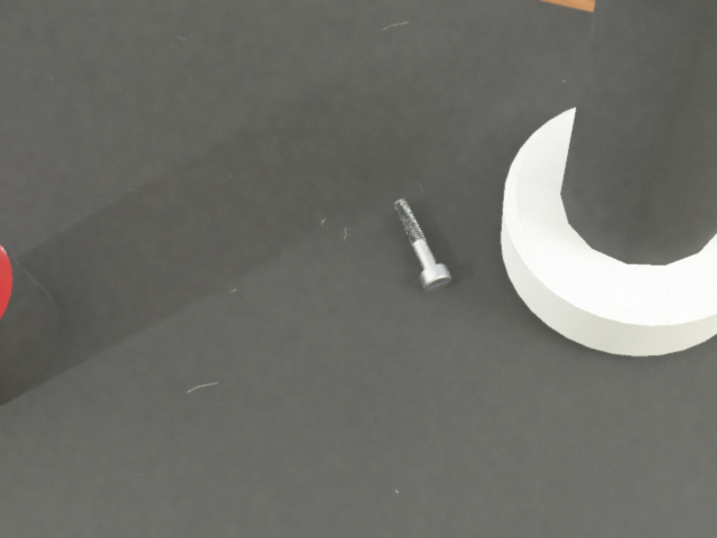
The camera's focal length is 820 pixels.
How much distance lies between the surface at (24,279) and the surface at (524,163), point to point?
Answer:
It comes to 7.6 inches.
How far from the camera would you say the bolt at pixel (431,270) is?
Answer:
12.2 inches, roughly.
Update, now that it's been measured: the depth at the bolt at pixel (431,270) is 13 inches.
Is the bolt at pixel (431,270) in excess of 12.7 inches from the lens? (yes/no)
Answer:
yes
